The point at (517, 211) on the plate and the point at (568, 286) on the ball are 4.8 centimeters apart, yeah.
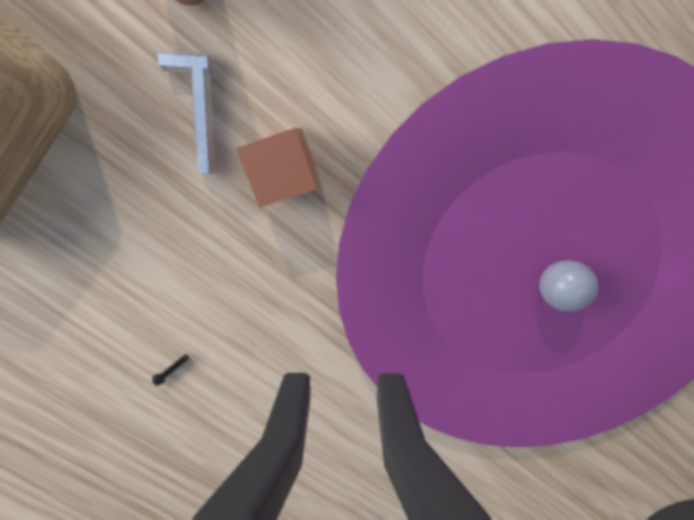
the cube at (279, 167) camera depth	18.3 centimeters.
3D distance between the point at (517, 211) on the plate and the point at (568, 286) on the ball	4.8 centimeters.
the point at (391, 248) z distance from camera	21.6 centimeters.
